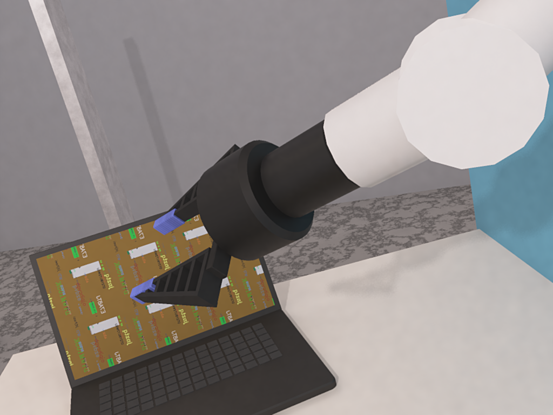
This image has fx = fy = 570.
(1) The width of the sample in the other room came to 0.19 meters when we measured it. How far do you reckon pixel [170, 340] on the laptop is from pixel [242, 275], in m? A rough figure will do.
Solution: 0.15
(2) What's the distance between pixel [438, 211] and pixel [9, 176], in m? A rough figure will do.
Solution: 2.95
